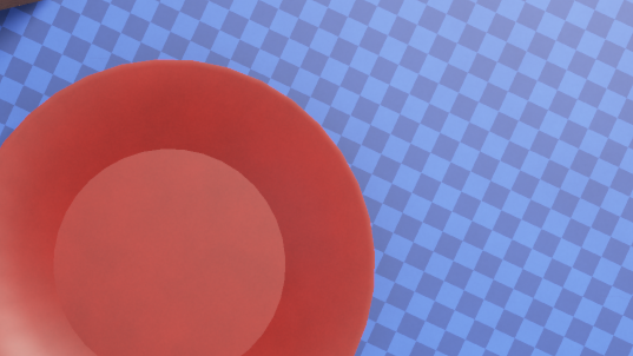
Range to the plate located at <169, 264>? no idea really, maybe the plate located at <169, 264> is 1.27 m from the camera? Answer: About 1.36 m
